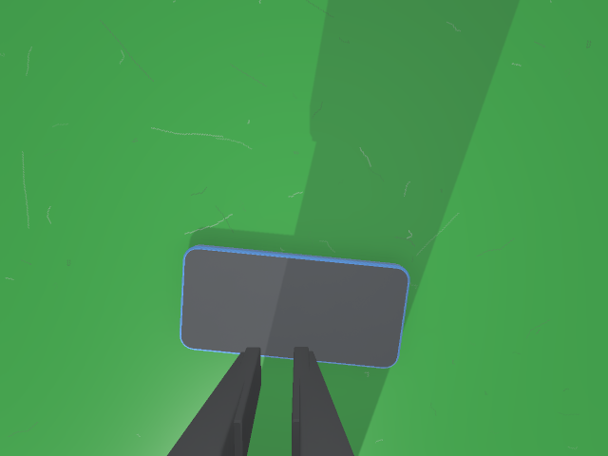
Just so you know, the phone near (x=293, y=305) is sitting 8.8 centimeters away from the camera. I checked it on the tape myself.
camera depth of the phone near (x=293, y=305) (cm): 8.8
